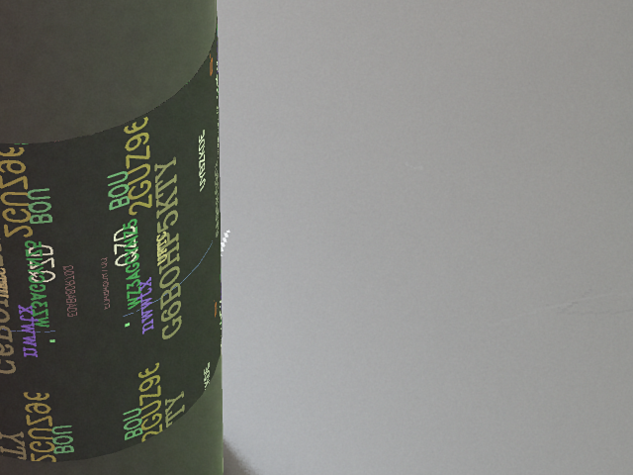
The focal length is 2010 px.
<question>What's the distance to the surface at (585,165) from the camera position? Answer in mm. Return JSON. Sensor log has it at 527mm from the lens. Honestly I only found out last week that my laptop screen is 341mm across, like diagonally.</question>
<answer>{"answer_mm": 527}</answer>
